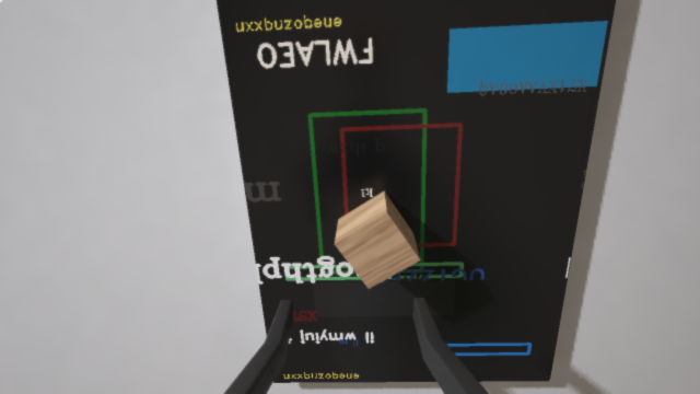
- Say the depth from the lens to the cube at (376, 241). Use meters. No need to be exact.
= 0.17
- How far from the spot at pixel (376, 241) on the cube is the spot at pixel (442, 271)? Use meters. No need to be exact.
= 0.05
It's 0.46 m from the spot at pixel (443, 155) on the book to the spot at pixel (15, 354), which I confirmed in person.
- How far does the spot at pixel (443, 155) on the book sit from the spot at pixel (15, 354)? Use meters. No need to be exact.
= 0.46
